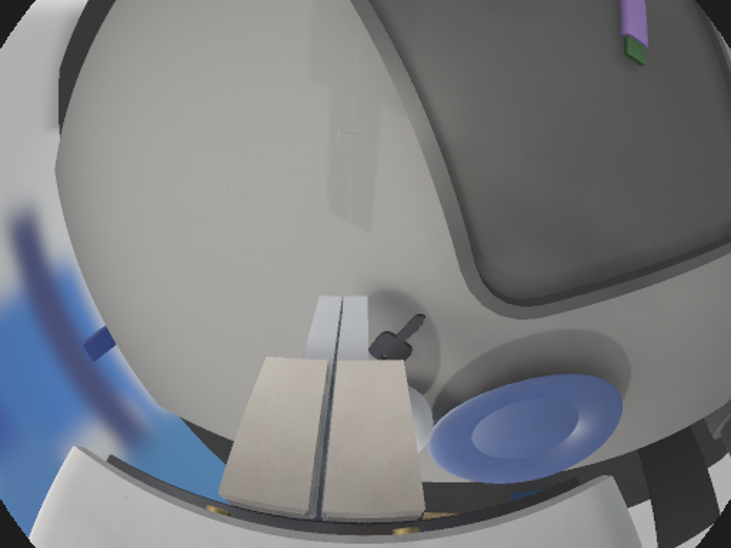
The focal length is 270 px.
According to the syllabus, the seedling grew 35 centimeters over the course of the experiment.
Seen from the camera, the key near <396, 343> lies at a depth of 16.1 centimeters.
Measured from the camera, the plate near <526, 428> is 16 centimeters away.
